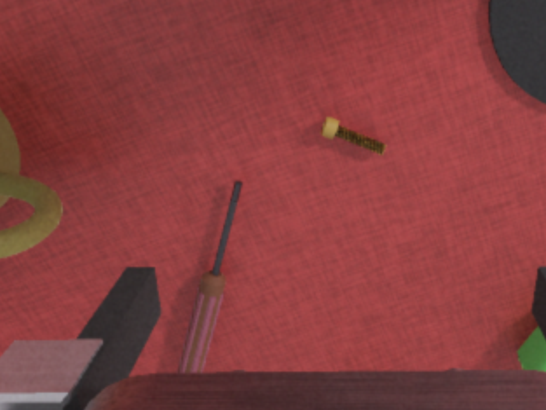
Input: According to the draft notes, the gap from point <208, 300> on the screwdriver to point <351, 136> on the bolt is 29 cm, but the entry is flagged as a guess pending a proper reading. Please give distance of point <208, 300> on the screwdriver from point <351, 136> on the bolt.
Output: 11.1 cm
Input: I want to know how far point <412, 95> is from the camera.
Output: 23.6 cm
